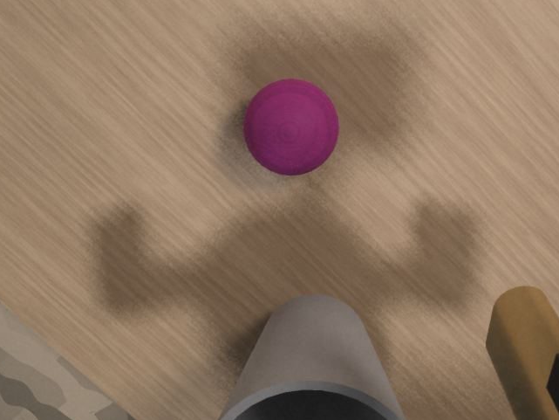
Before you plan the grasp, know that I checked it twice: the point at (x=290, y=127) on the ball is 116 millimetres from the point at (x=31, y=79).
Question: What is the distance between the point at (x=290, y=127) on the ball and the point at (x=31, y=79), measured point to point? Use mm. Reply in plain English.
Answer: It's 116 millimetres.

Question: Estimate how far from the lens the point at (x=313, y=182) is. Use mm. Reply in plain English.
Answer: It's 254 millimetres away.

